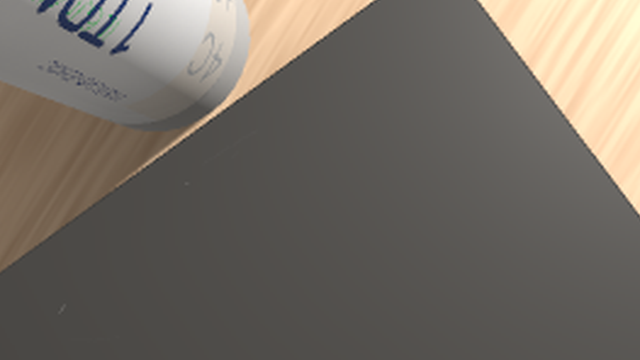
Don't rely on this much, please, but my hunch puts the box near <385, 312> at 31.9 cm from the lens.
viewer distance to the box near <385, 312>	18.3 cm
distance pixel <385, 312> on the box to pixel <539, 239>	4 cm
